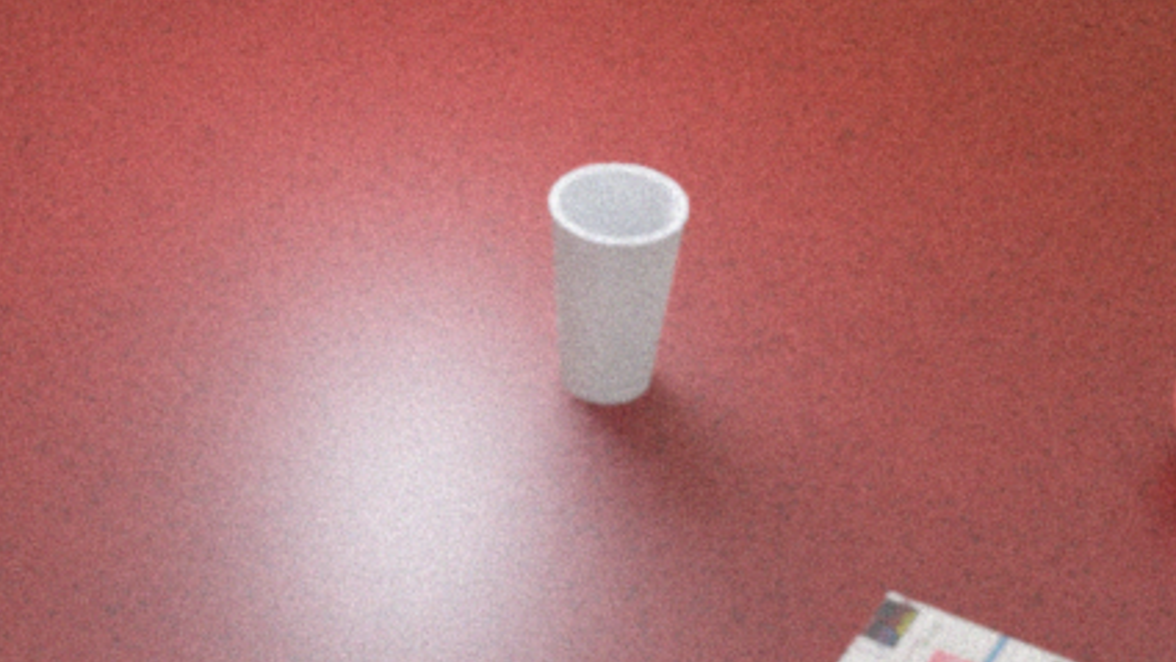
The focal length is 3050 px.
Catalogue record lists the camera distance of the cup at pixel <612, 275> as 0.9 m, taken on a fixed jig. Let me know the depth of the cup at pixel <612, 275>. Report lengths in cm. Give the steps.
Distance ≈ 90.0 cm (your figure)
There's nothing to calculate: the depth is 90.0 cm.
